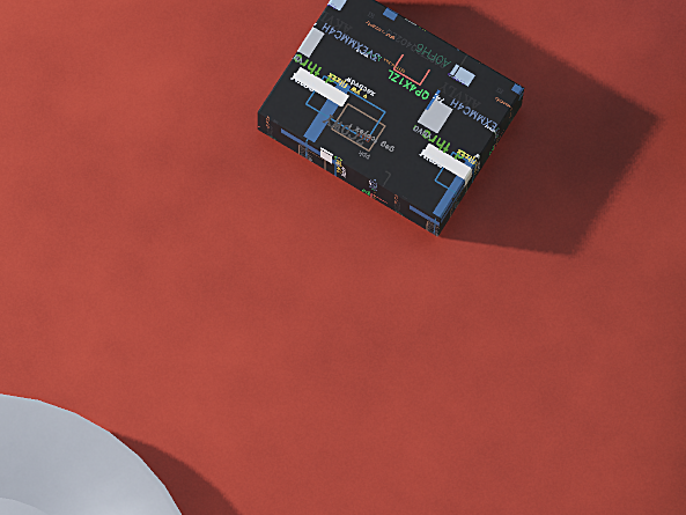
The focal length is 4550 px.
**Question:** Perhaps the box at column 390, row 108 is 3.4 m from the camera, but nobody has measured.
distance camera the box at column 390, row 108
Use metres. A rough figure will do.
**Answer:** 1.9 m from the camera.

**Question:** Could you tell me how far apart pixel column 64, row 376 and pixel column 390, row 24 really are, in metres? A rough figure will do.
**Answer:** approx 0.2 m

